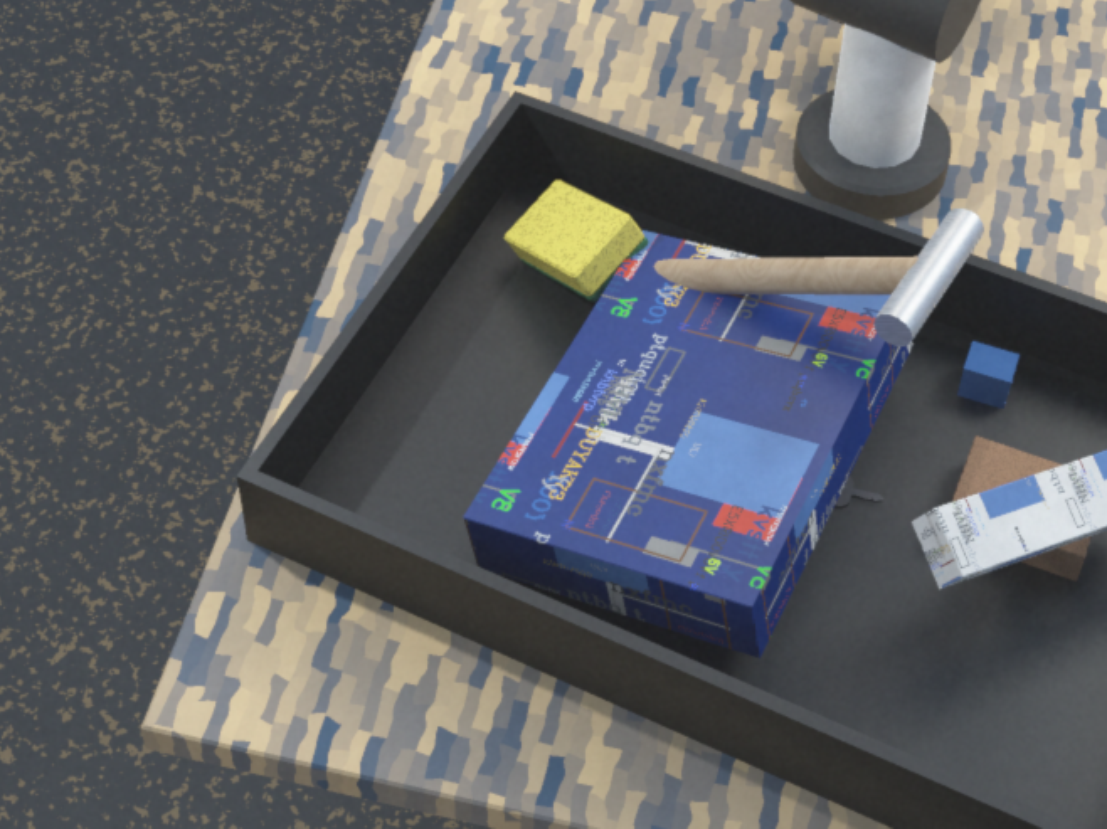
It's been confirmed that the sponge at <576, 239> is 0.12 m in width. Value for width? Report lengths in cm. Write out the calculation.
Physical span ≈ 12.0 cm, as given
There's nothing to calculate: the width is 12.0 cm.
